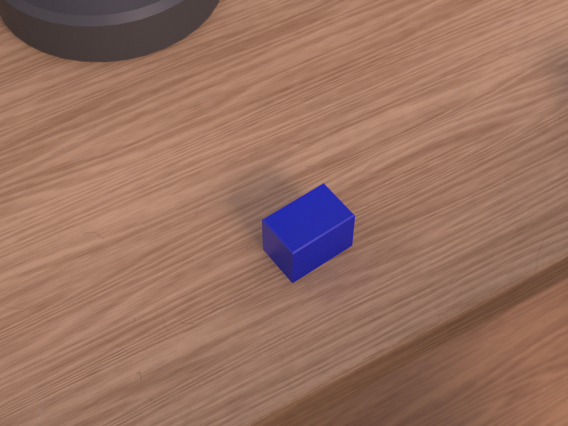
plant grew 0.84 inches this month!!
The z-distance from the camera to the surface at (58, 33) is 20 inches.
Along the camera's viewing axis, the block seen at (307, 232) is 17 inches out.
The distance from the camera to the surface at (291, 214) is 17 inches.
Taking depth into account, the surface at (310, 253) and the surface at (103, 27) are 7 inches apart.
